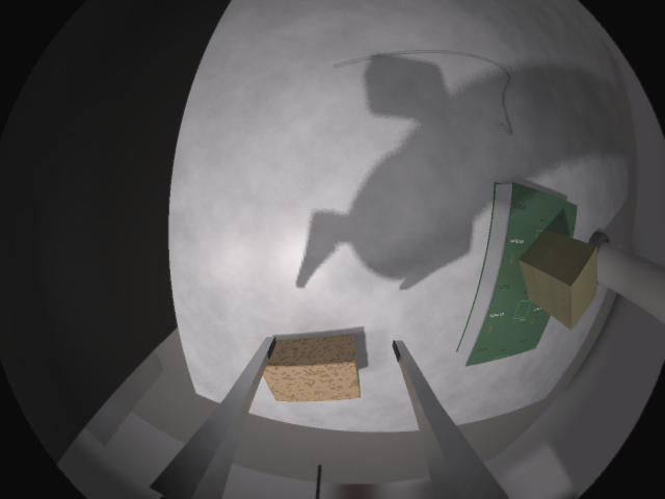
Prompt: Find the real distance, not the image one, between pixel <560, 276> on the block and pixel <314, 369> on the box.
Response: 8.2 in

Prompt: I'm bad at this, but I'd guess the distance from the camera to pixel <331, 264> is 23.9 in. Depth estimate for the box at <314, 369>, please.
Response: 6.3 in

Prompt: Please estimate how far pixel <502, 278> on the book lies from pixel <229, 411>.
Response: 8.4 in

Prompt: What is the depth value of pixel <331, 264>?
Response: 7 in

